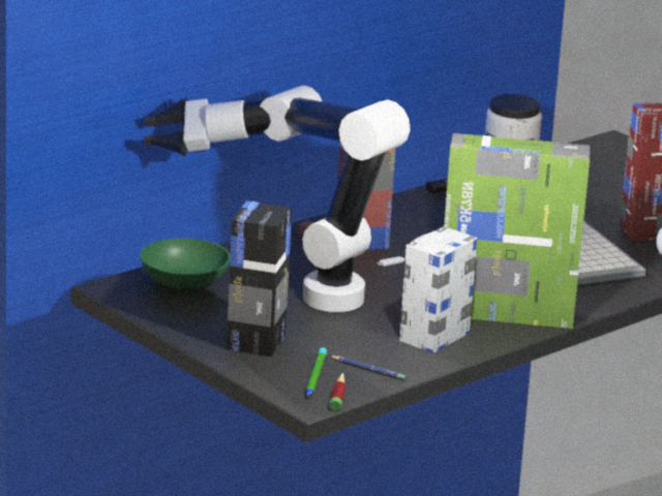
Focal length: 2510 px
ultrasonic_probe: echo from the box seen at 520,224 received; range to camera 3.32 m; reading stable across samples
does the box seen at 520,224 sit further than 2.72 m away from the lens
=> yes
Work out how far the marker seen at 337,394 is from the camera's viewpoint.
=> about 3.12 m
